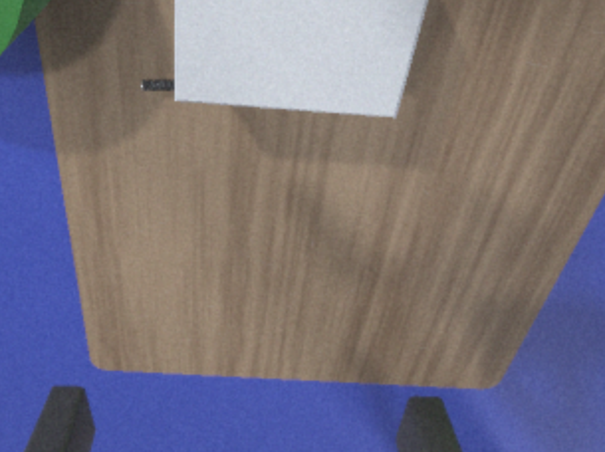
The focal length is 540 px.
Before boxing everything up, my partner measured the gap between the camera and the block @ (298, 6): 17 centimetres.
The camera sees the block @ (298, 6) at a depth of 17 centimetres.
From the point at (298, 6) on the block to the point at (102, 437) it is 41 centimetres.
